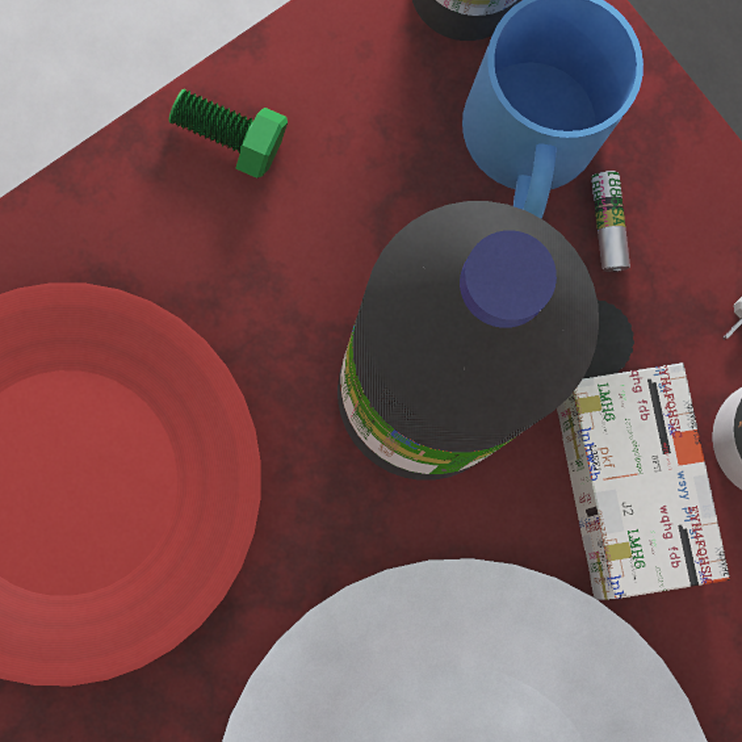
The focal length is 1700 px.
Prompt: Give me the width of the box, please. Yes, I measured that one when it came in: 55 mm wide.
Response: 55 mm.

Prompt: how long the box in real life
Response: Approximately 89 mm.

